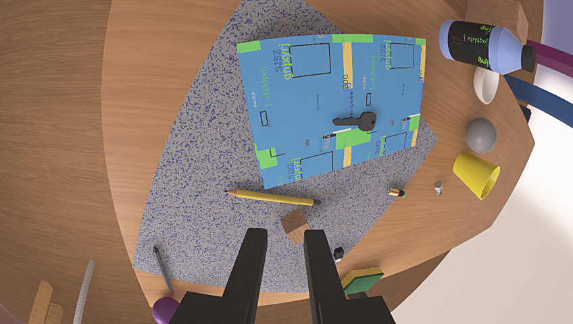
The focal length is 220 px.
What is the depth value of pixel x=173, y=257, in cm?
25.6 cm
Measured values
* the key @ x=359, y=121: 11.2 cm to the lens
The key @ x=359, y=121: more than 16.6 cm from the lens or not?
no
